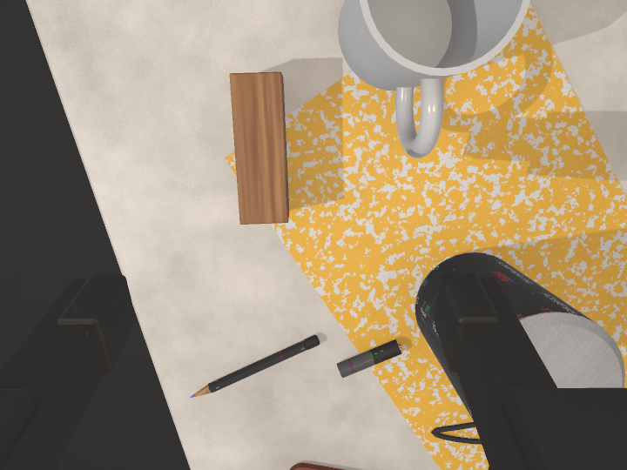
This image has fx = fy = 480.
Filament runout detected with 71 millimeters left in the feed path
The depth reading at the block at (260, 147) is 259 millimeters.
